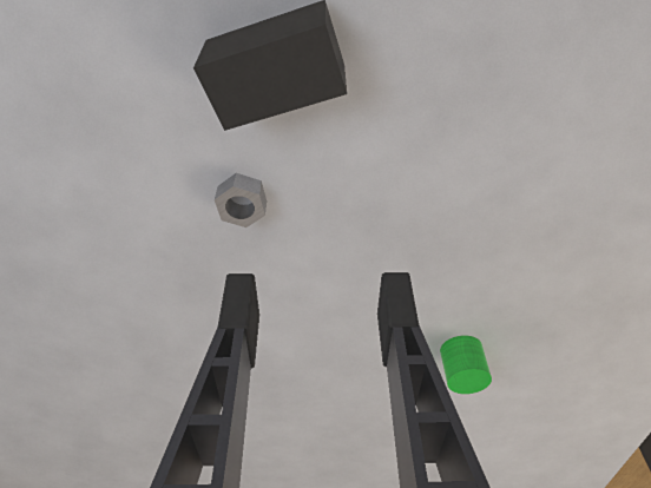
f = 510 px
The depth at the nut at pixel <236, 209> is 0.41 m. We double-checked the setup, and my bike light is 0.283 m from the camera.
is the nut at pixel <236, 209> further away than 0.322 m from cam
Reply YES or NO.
YES

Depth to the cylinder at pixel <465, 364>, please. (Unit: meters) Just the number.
0.506

